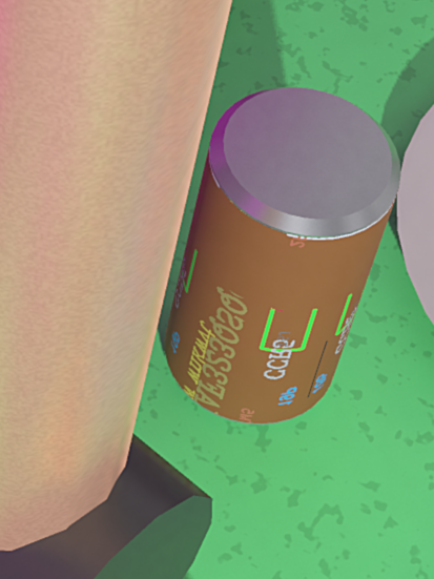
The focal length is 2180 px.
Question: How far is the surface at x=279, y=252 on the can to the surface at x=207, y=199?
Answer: roughly 3.3 cm

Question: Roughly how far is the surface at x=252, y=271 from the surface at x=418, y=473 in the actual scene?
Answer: It comes to 12.2 cm.

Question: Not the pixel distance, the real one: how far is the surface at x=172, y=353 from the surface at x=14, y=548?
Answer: Around 22.9 cm, point to point.

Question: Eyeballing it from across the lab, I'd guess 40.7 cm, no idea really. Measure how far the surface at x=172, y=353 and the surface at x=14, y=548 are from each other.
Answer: Straight line: 22.9 cm.

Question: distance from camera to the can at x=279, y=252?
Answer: Estimated at 72.7 cm.

